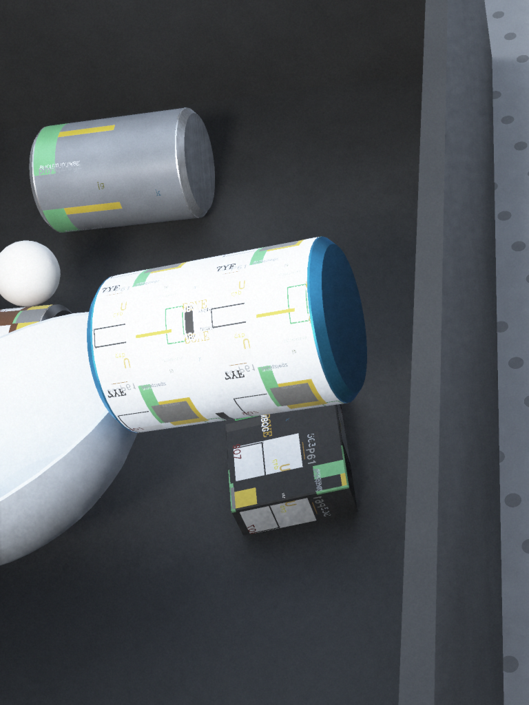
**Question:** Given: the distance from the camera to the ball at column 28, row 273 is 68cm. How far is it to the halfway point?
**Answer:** 34cm

